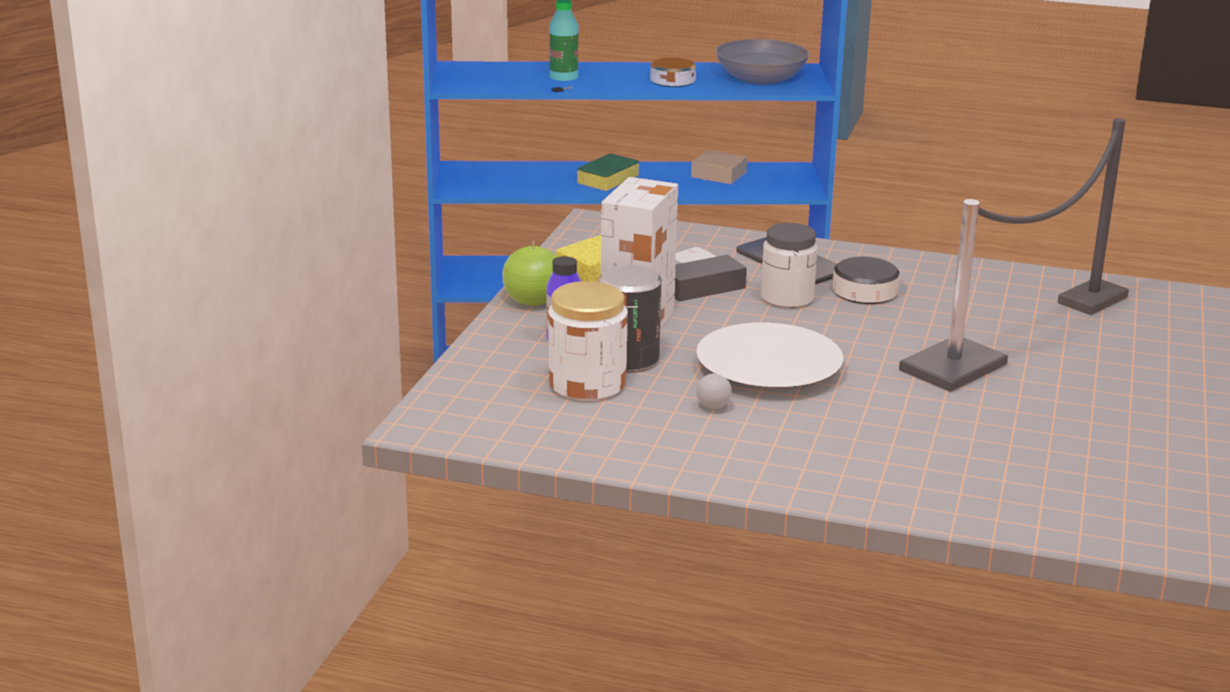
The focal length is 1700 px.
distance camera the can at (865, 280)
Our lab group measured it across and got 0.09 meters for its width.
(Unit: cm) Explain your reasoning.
Real size = 9.0 cm, as given
Endpoints: (833, 280), (898, 280)
Size in the image = 898 - 833 = 65 px
Distance = focal length × real size / size in the image = 1700 × 9.0 / 65 = 235.4 cm
